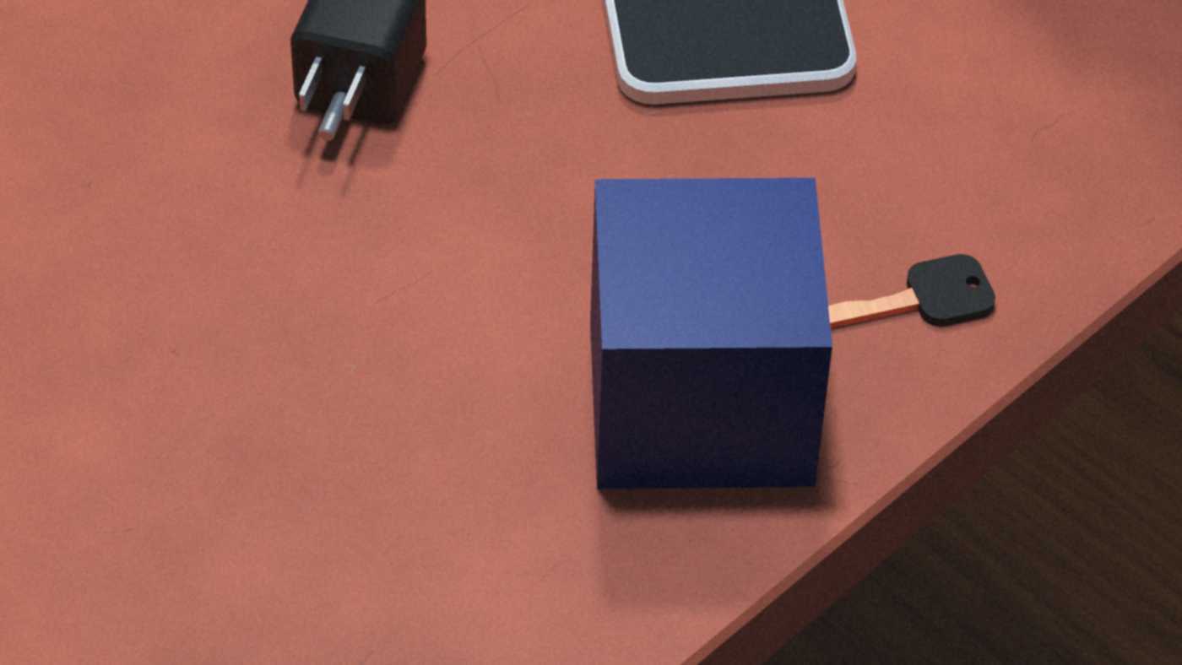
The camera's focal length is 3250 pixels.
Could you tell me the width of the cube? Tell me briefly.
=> Probably around 6.2 centimeters.
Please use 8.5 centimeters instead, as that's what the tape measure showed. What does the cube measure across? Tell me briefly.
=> I'll go with the given 8.5 centimeters.
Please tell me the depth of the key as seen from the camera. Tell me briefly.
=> It's 120.5 centimeters away.
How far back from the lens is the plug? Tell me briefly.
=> 123.4 centimeters.
